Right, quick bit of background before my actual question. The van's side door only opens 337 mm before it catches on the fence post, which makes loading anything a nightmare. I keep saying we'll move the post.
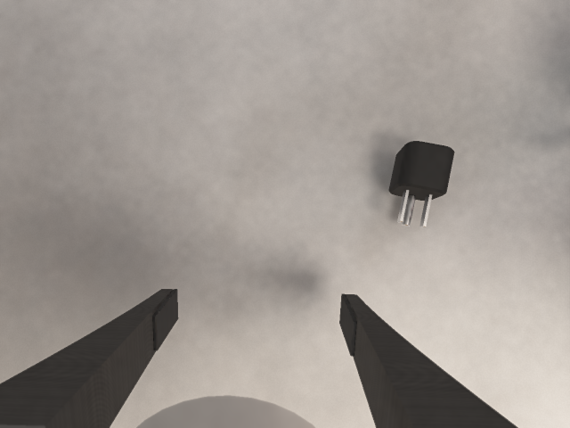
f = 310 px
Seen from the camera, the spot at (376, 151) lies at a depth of 205 mm.
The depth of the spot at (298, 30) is 219 mm.
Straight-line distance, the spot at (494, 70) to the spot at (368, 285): 161 mm.
